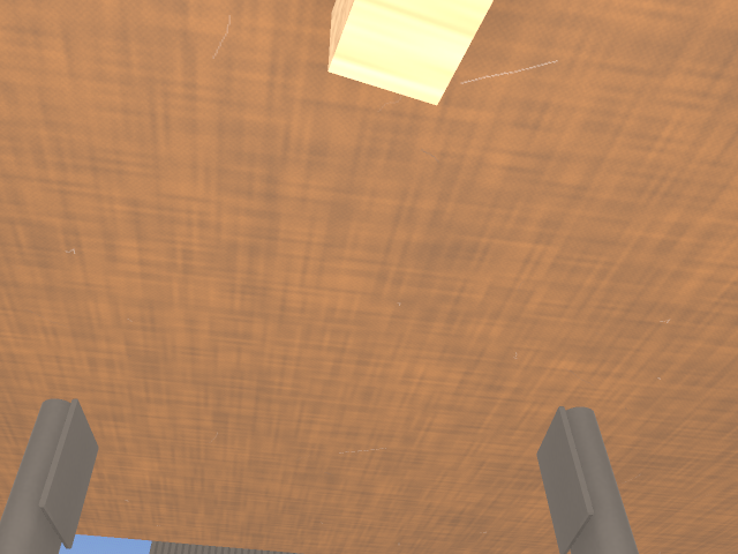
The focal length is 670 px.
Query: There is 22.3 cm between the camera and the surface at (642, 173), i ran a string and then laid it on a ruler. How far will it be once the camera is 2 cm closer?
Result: 20.3 cm
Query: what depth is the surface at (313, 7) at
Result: 17.8 cm
